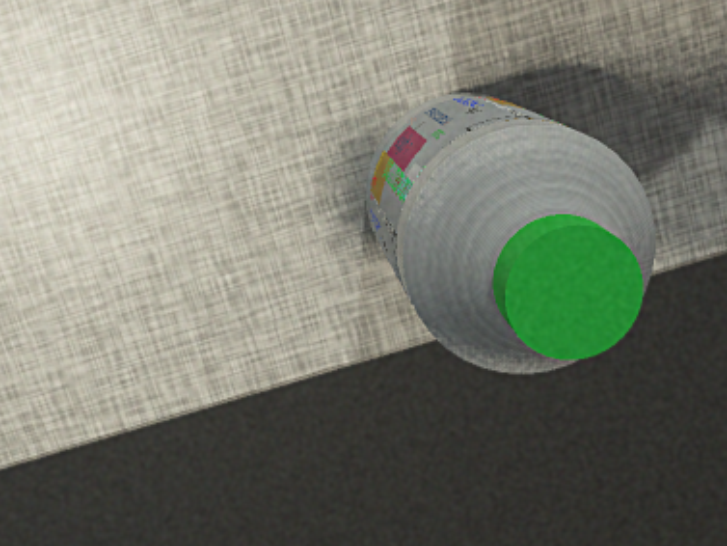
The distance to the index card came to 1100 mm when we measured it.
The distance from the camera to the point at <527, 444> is 1078 mm.
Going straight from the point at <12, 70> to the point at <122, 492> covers 744 mm.
